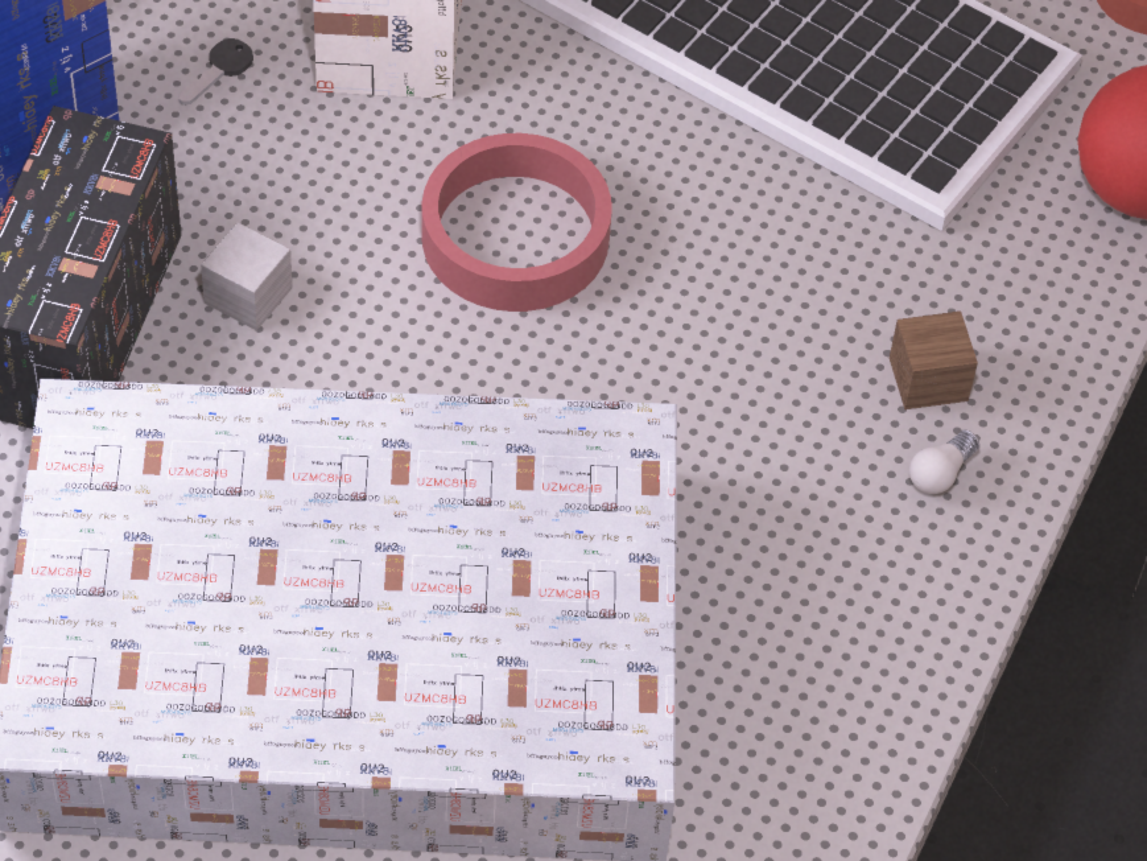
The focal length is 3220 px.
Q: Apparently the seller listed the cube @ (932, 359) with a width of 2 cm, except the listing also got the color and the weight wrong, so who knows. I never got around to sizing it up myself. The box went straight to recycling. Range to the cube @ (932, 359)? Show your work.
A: Real span ≈ 3.9 cm
Edges: (892, 365), (974, 354)
Span in pixels = √((974 - 892)² + (365 - 354)²) = 83 px
Distance = focal length · real span / span in pixels = 3220 · 3.9 / 83 = 151.3 cm
